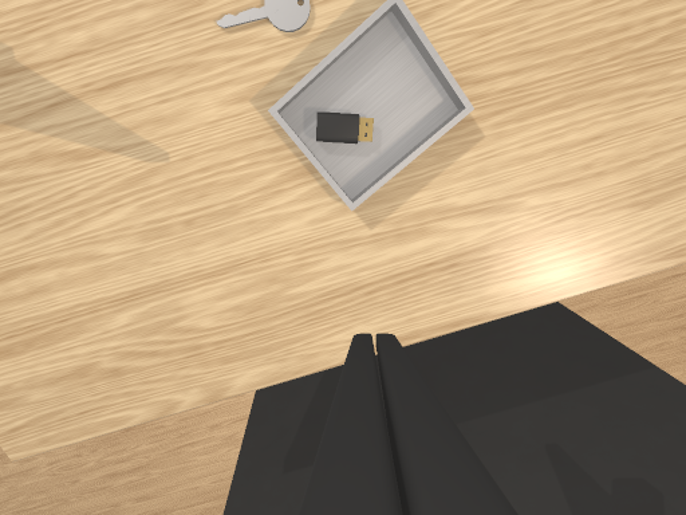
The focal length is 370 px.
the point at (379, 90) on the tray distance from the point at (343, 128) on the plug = 3.4cm.
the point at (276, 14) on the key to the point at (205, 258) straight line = 16cm.
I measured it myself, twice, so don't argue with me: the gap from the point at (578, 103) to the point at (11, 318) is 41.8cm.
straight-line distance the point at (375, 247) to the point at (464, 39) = 14.2cm.
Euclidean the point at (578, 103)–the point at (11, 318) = 41.8cm.
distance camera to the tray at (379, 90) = 23.2cm.
